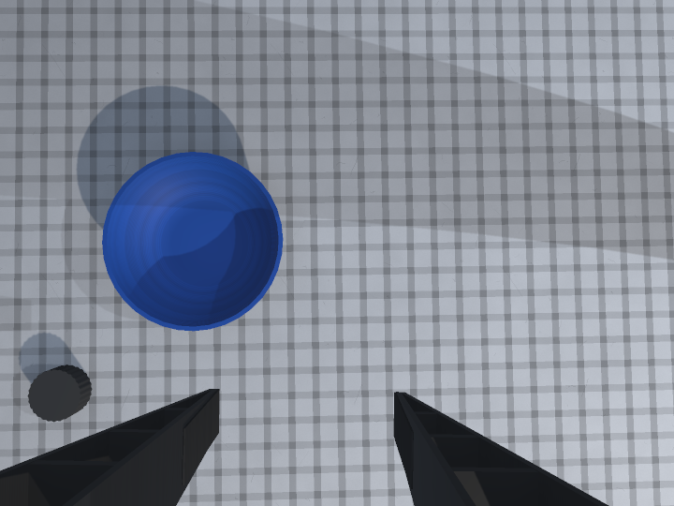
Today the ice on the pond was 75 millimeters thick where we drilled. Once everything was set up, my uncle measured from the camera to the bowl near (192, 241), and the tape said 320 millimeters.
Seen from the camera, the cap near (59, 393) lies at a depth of 303 millimeters.
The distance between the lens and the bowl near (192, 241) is 320 millimeters.
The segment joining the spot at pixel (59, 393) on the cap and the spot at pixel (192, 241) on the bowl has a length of 138 millimeters.
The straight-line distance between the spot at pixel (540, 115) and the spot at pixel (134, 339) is 348 millimeters.
